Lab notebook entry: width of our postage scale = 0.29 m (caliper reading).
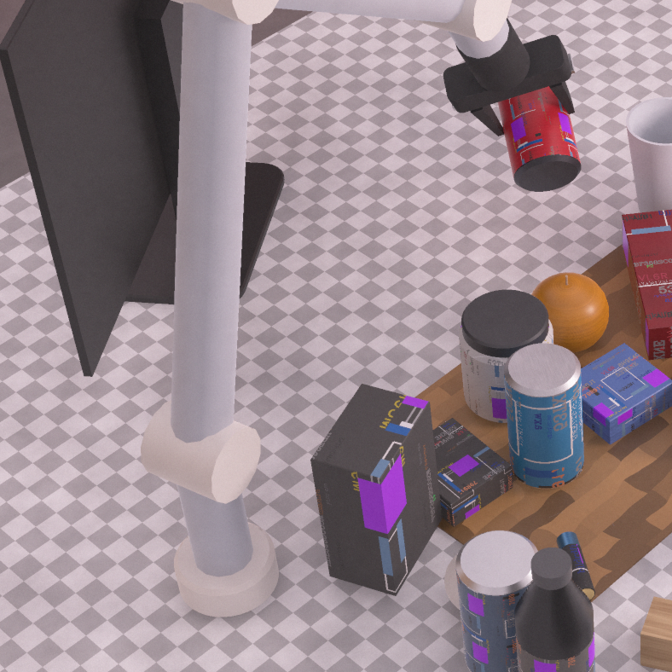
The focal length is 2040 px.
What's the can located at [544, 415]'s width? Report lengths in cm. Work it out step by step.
Distance ~ 175.6 cm
Endpoints: (507, 417), (582, 414)
Apparent size = sqrt((582 - 507)**2 + (417 - 414)**2) = 75 px
Real size = distance * apparent size / focal length = 175.6 * 75 / 2040 = 6.5 cm
